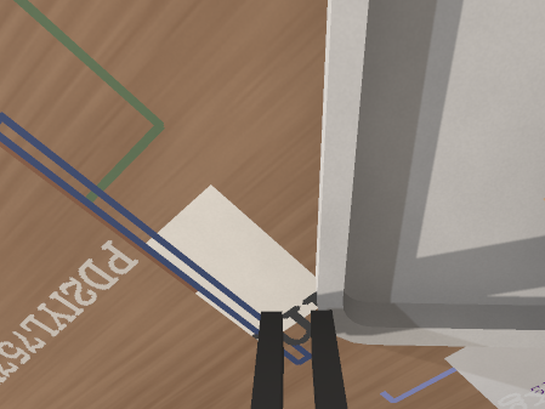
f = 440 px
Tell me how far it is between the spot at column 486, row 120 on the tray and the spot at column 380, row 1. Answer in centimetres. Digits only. 3.9
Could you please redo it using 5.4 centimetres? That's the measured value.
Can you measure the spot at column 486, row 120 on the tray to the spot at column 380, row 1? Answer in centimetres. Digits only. 5.4
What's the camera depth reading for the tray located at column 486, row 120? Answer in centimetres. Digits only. 14.8
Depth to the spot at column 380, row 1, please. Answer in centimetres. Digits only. 13.3
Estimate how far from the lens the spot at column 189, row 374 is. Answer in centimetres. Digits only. 22.6
